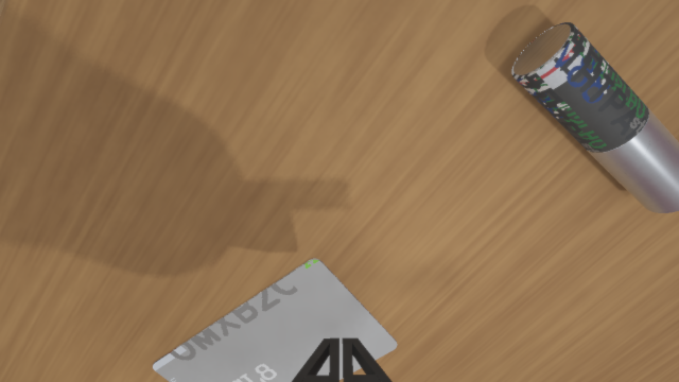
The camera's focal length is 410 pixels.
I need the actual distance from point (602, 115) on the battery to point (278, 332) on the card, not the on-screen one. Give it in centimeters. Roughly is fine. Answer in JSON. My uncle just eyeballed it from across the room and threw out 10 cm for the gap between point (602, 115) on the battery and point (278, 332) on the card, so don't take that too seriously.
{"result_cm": 13}

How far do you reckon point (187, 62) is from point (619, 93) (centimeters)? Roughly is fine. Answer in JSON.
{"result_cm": 12}

